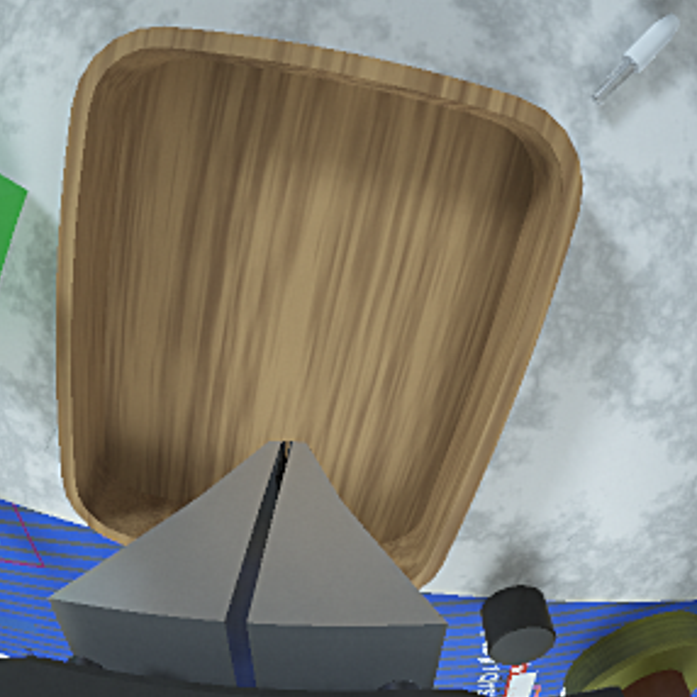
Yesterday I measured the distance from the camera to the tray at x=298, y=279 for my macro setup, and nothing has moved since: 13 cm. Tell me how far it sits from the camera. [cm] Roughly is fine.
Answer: 13 cm
